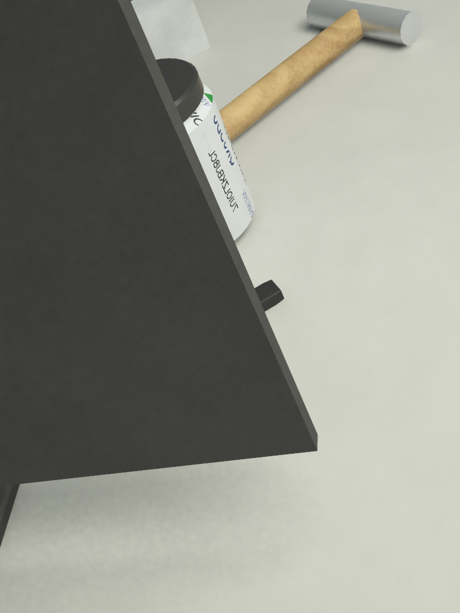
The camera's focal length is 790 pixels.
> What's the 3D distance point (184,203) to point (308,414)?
118mm
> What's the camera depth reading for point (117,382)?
300mm
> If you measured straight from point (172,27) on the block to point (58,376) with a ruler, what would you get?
529mm
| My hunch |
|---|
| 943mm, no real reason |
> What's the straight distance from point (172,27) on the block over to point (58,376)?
529mm
